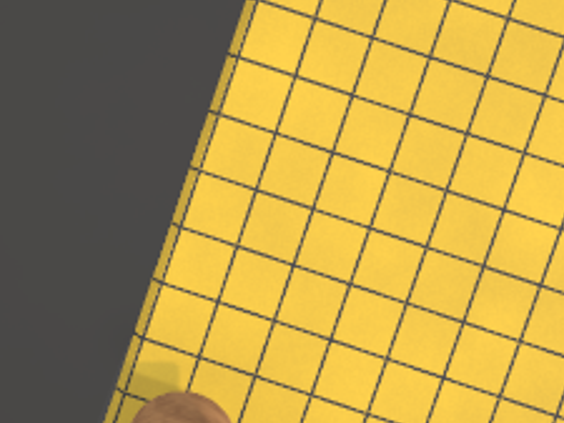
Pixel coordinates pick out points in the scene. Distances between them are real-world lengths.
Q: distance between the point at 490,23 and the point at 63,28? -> 0.92 meters.
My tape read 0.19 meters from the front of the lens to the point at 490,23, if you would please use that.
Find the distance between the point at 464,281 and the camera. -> 0.197 meters.
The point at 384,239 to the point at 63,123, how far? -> 0.906 meters.
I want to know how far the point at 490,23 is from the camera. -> 0.19 meters.
